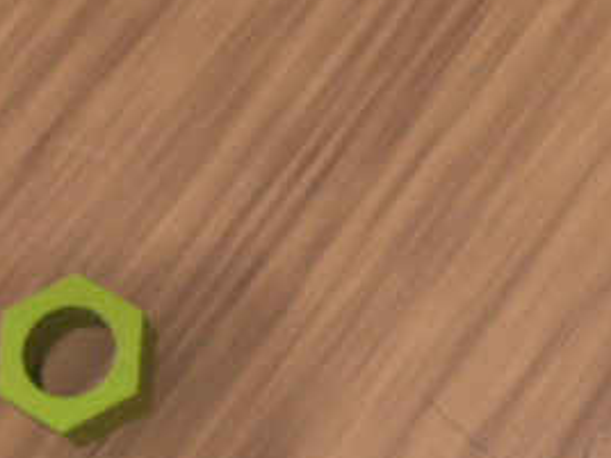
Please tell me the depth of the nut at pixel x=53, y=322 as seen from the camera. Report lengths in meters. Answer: 0.198 meters.
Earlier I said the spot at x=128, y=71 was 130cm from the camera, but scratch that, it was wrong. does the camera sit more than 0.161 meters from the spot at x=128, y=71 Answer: Yes.
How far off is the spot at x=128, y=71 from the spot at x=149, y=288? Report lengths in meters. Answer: 0.028 meters.
